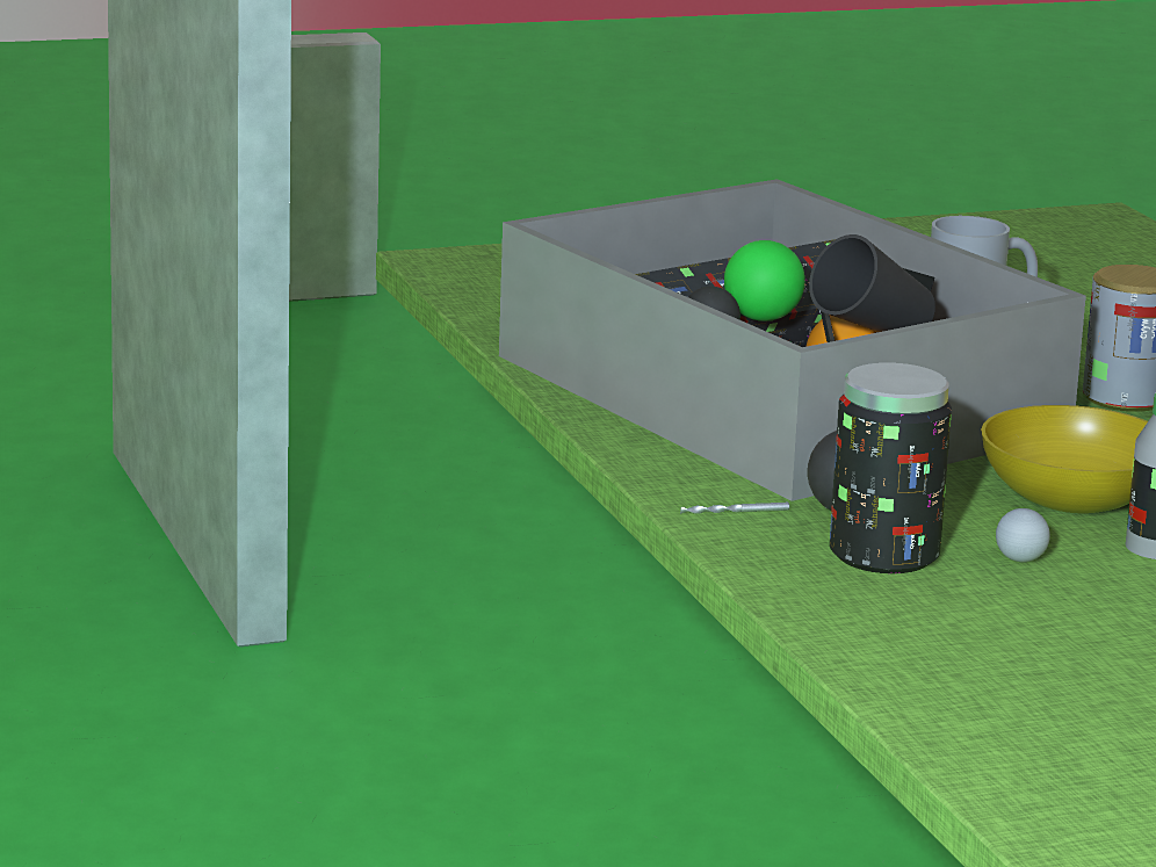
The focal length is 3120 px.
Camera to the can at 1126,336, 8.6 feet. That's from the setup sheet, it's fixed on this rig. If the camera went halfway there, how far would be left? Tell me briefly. That would be 4.3 feet.
